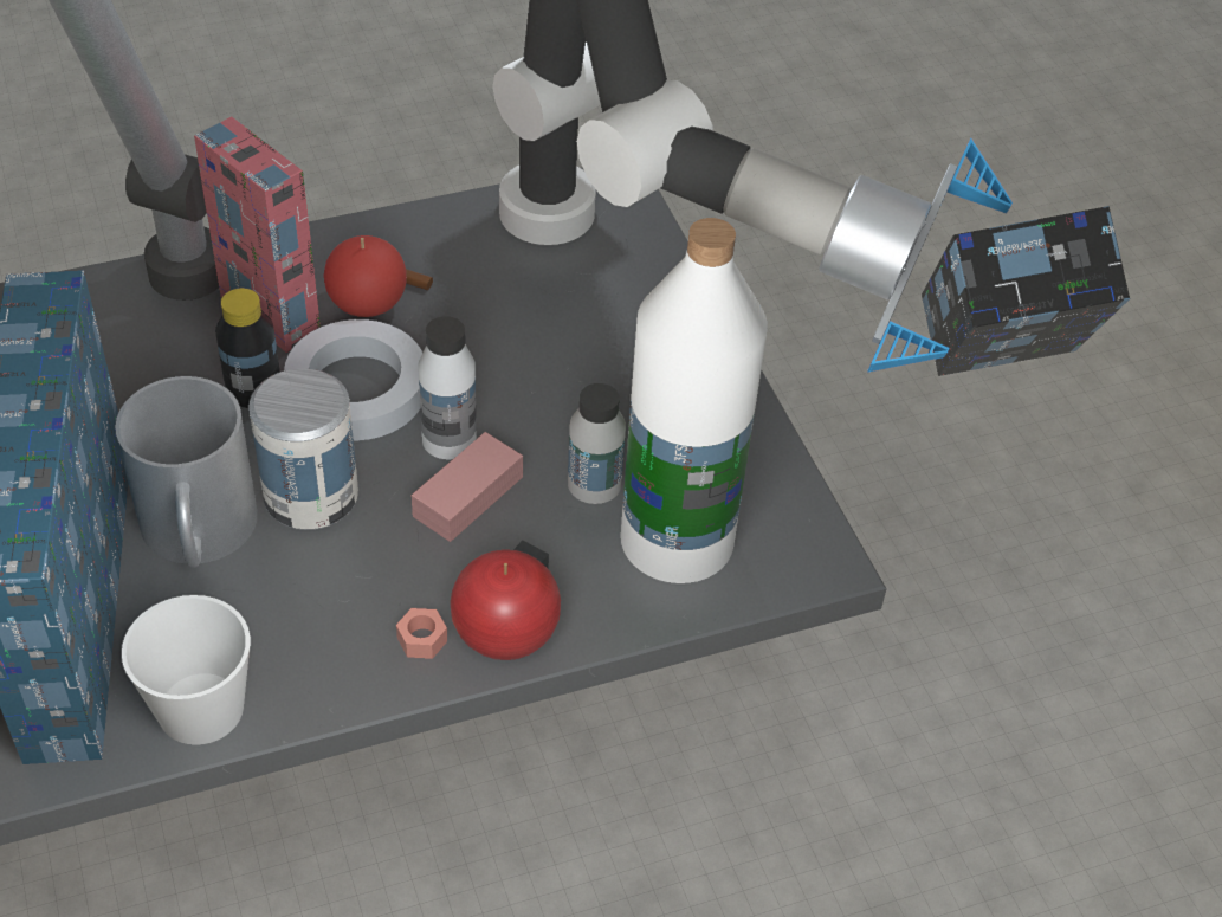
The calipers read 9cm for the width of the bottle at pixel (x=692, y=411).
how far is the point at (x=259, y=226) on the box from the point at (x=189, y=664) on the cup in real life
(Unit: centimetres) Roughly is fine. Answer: Straight line: 39cm.
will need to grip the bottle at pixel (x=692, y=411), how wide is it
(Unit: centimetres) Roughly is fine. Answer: The answer is 9cm.
